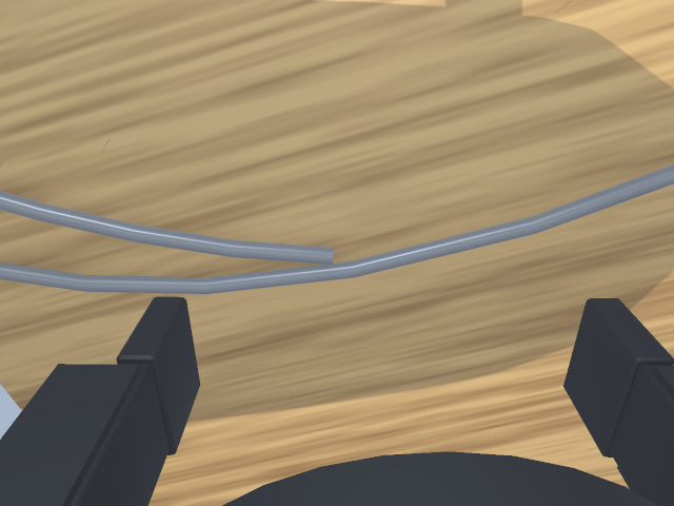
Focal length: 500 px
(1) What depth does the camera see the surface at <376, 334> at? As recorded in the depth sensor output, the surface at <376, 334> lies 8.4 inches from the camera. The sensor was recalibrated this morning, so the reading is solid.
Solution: According to the information above, 8.4 inches.
